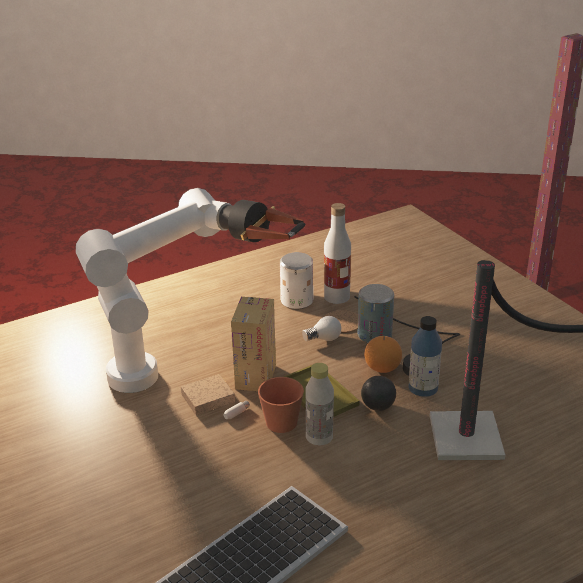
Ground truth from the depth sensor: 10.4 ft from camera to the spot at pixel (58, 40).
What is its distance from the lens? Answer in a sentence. Relative to the camera, the spot at pixel (58, 40) sits at a depth of 10.4 ft.
